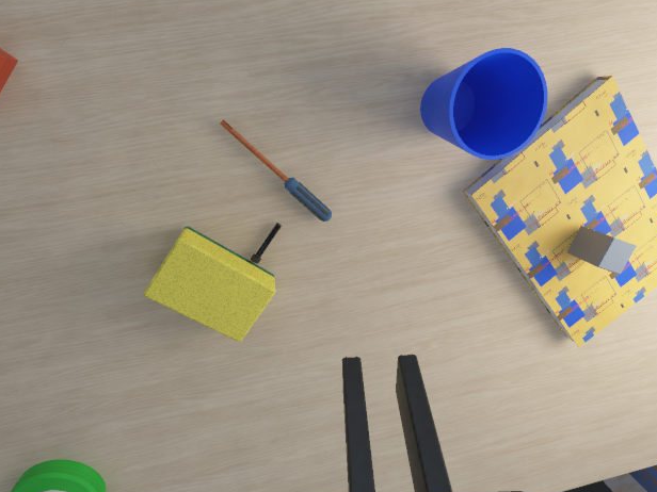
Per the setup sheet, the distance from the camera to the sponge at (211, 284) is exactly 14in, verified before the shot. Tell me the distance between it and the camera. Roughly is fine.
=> 14in.
